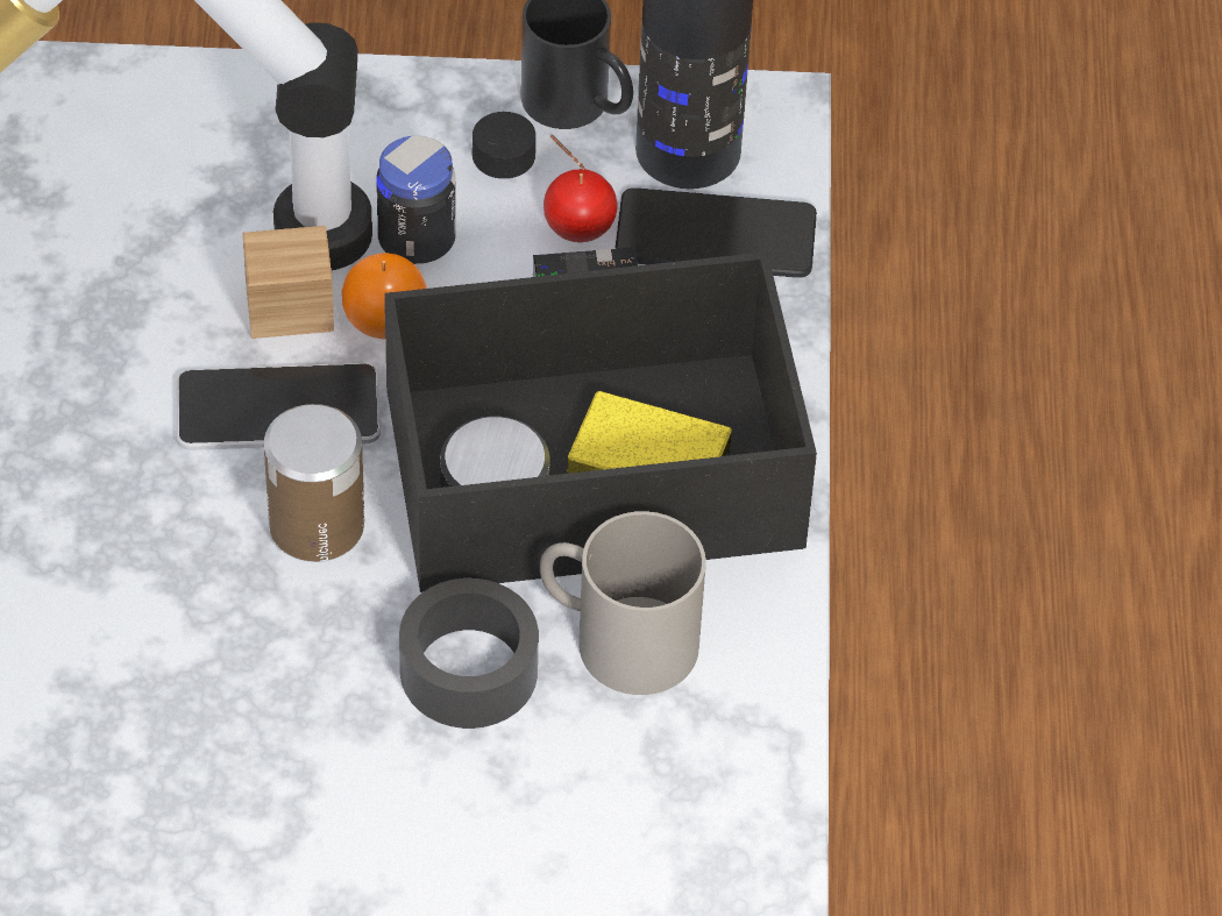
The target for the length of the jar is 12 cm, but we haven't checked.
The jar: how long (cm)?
11 cm

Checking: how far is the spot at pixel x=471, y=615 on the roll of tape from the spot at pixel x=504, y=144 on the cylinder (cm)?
47 cm

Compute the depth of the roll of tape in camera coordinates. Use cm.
306 cm

